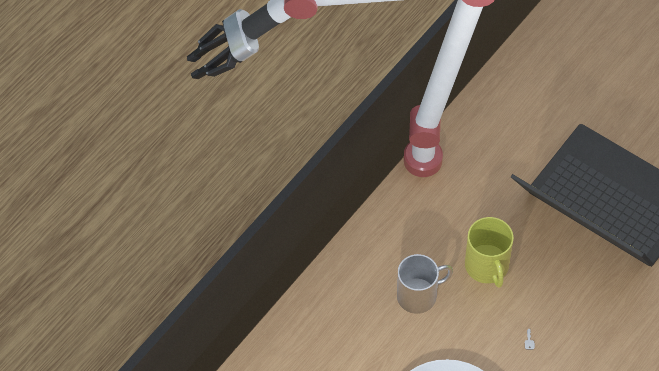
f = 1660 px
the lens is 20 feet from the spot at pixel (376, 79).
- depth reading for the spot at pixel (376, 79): 20 feet.
